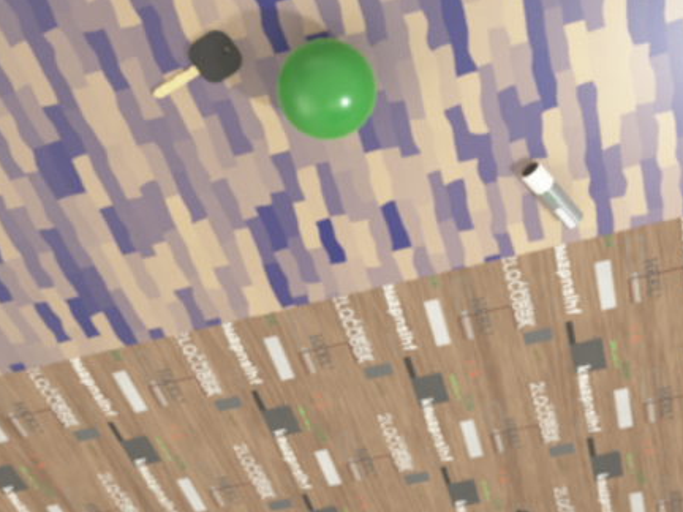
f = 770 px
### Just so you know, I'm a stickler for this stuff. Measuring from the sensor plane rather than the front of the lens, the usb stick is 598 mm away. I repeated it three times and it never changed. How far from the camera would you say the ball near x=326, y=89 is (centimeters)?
41.2

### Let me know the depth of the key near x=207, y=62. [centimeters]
46

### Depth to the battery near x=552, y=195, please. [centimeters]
48.6

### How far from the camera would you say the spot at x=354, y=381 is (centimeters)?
142.3

